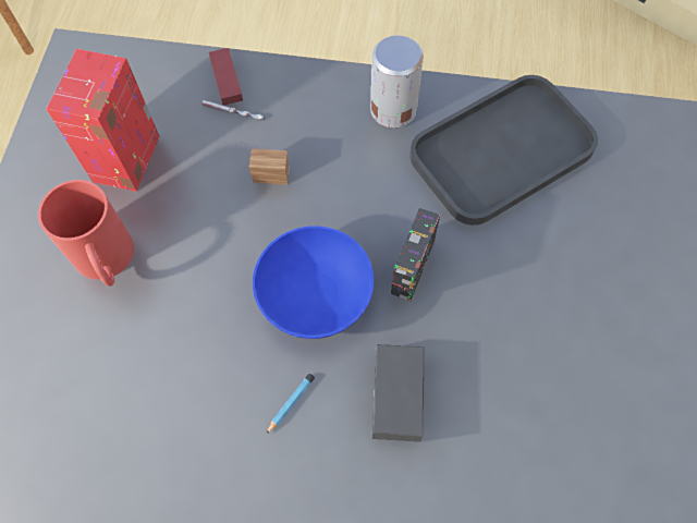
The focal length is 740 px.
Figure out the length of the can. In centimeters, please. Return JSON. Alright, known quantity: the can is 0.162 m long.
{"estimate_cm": 16.2}

